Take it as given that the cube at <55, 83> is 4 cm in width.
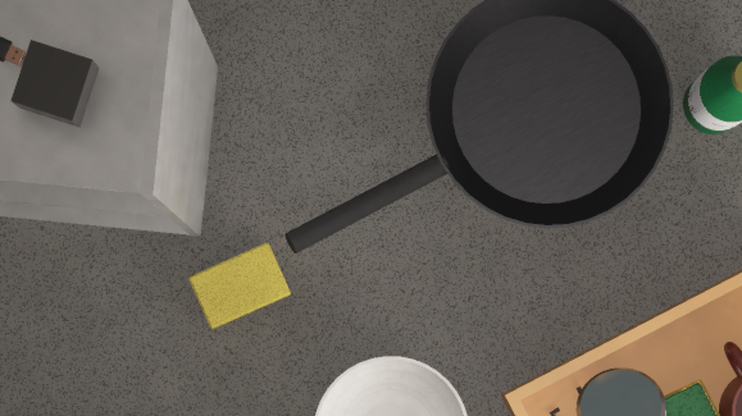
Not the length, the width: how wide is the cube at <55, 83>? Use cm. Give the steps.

Actual size ~ 4.0 cm (your figure)
No estimate is needed, so the answer is 4.0 cm.
